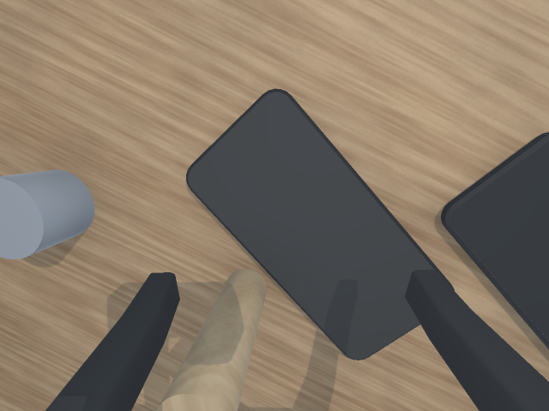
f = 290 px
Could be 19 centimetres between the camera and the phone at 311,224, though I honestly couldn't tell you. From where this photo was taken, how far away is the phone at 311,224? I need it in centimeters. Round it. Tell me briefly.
Roughly 16 centimetres from the viewpoint.
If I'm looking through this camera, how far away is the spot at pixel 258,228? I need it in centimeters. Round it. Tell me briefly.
16 centimetres.
